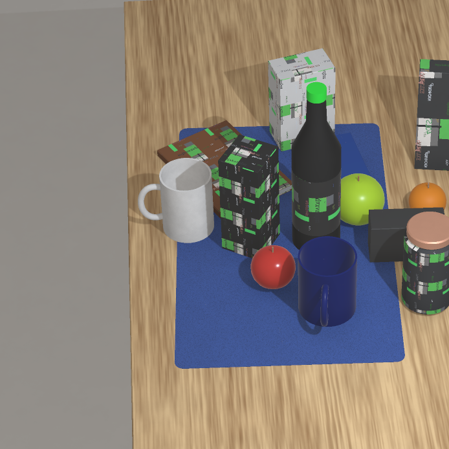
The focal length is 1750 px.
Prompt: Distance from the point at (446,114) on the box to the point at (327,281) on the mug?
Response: about 0.4 meters

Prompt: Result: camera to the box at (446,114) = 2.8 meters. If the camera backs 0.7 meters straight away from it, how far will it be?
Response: 3.5 meters

